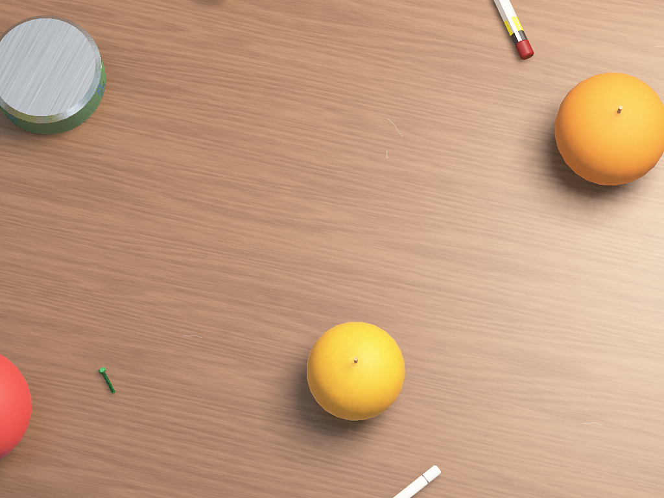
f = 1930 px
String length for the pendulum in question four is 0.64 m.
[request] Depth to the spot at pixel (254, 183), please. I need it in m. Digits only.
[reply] 1.43
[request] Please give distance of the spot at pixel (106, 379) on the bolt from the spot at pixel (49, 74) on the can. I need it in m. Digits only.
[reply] 0.23
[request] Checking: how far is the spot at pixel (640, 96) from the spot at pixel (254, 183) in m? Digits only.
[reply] 0.29
